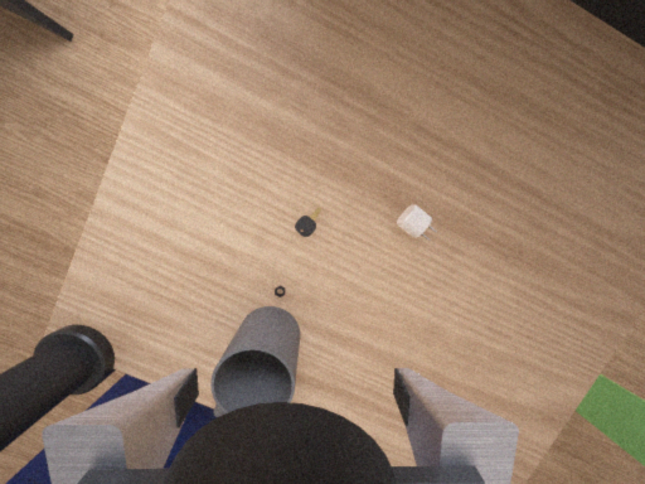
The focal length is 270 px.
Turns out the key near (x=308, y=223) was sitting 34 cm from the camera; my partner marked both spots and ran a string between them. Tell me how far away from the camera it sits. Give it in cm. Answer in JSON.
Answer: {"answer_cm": 34}
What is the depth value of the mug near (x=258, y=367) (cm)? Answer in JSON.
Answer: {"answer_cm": 35}
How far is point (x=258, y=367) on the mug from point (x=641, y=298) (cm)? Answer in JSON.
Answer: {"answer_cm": 54}
